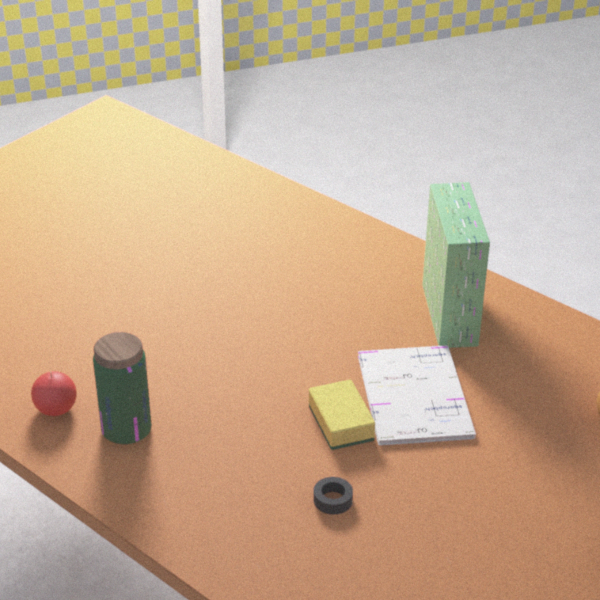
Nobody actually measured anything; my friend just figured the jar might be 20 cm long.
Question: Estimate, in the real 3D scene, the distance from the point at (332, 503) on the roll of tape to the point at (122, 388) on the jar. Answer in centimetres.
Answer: 32 cm

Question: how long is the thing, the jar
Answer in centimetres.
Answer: 16 cm

